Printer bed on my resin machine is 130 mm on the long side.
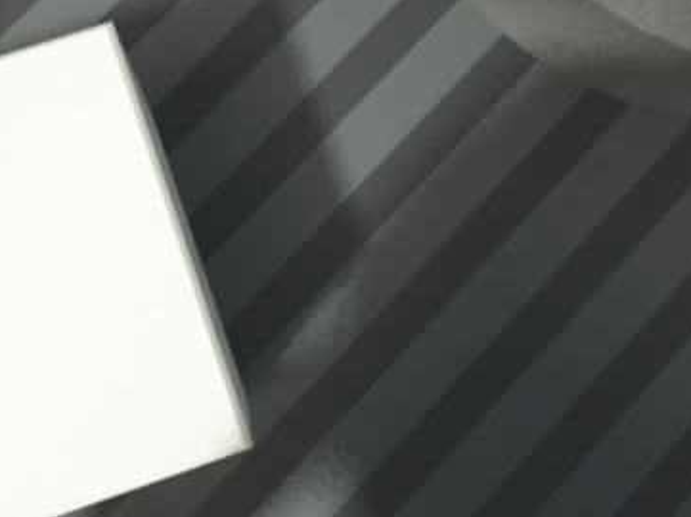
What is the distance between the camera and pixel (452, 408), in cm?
13.4
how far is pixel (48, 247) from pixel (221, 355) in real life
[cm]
2.1
